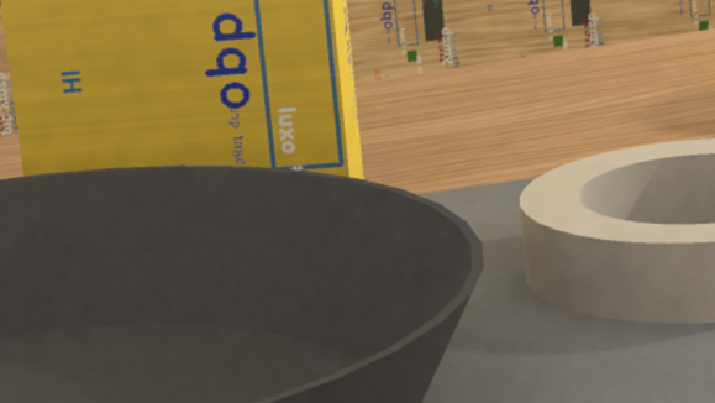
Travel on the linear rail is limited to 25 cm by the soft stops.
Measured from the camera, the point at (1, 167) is 100.7 cm away.
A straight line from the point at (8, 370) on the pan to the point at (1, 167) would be 25.1 cm long.
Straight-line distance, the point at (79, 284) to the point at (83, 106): 6.1 cm.
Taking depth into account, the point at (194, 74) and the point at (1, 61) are 315.6 cm apart.
